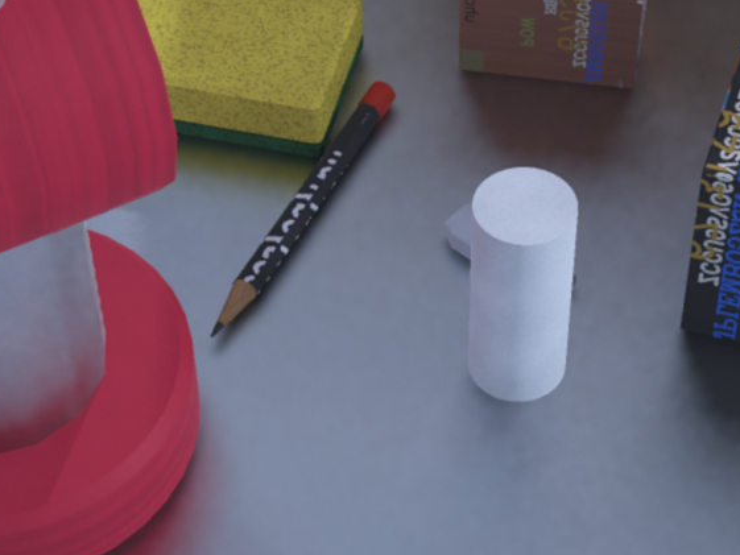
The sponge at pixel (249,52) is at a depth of 806 mm.
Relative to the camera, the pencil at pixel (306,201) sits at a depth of 782 mm.
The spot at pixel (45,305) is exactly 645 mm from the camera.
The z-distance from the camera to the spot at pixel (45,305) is 645 mm.
